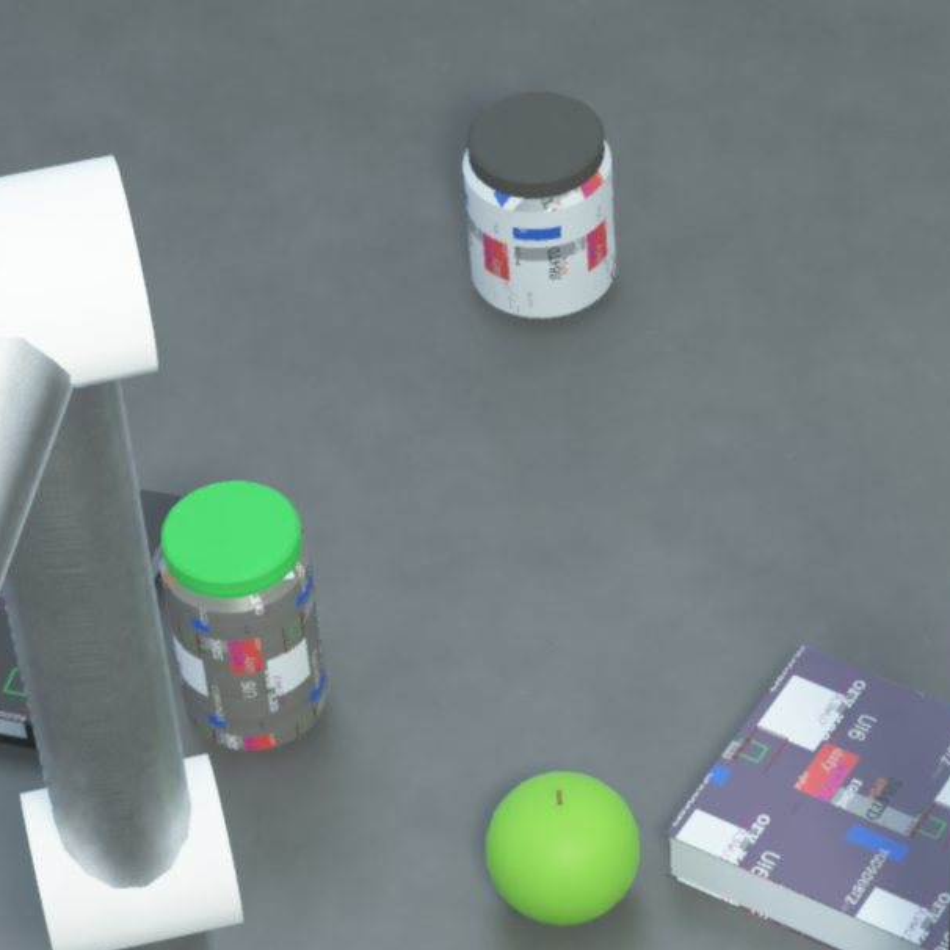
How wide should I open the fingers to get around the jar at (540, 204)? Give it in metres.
~0.08 metres
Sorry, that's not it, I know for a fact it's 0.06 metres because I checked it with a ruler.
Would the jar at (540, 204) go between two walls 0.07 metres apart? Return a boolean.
true
